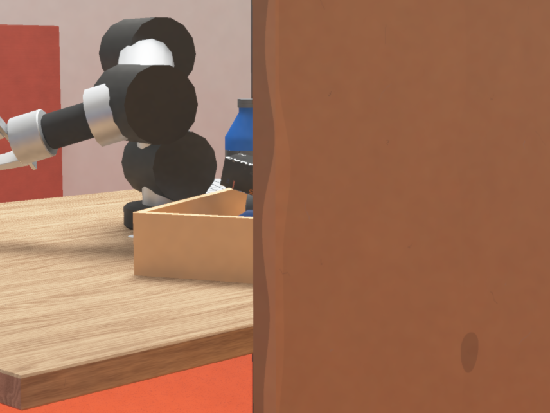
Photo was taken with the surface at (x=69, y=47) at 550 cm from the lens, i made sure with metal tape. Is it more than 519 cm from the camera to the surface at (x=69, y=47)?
Yes
